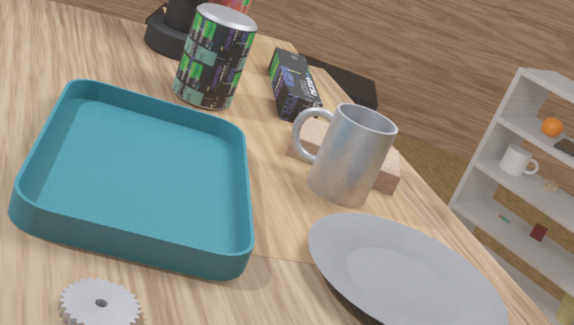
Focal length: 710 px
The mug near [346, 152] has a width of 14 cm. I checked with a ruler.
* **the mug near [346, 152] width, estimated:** 14 cm
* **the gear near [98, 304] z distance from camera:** 63.5 cm
